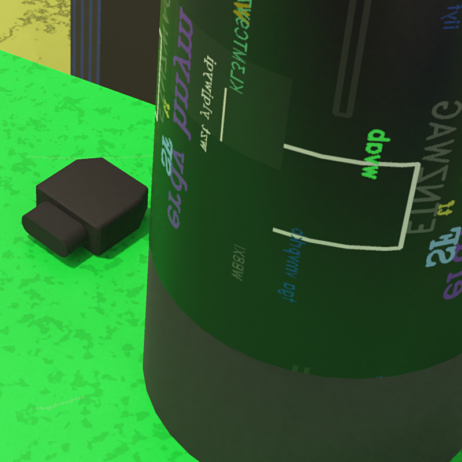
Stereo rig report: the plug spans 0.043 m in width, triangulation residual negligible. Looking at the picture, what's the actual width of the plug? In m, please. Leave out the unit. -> 0.043
